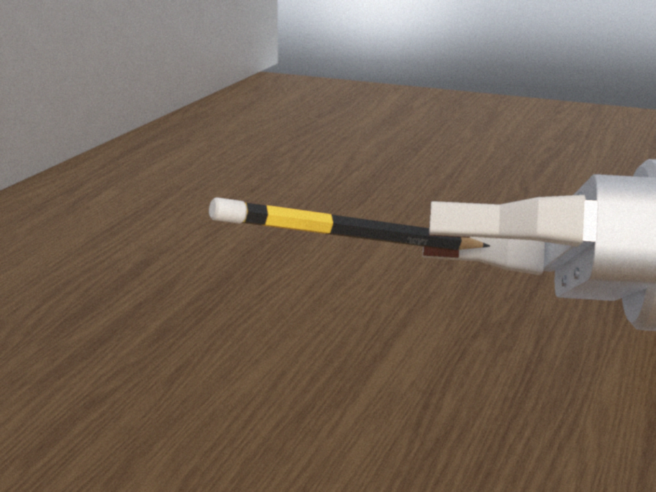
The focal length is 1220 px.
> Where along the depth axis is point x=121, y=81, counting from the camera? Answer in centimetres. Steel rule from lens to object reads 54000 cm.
About 421.9 cm, going by the photo. Is 54000 cm a typo?
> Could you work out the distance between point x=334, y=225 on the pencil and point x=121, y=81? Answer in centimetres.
381.7 cm
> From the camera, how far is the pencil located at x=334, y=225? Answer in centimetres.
51.3 cm
